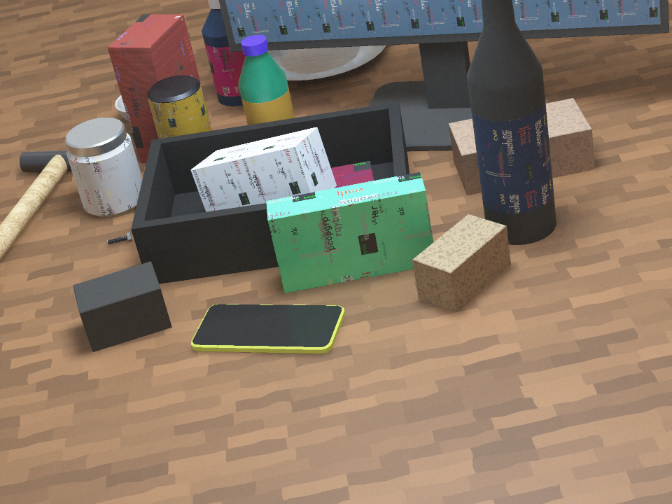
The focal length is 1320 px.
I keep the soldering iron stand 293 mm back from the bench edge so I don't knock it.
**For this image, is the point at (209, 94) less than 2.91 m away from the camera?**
Yes

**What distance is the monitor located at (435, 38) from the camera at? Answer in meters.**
About 1.61 m

